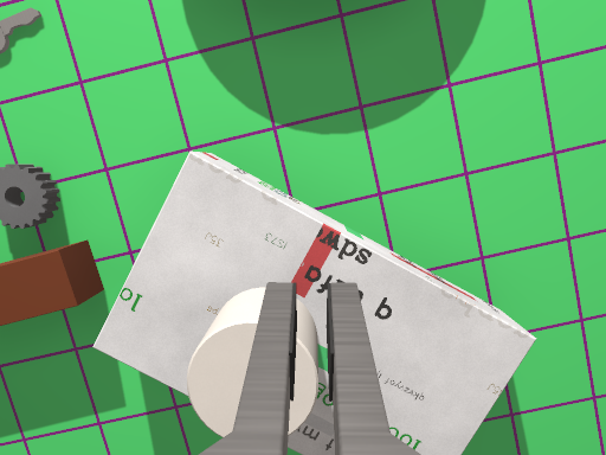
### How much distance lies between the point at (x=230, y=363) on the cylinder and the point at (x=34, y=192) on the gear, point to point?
About 16.6 centimetres.

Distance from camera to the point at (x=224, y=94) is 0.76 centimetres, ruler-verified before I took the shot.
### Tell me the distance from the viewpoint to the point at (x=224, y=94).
That 0.76 centimetres doesn't fit this picture. I'd estimate 27.2 centimetres.

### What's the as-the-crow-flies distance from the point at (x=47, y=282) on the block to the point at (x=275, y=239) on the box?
About 13.1 centimetres.

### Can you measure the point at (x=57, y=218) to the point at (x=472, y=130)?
About 25.6 centimetres.

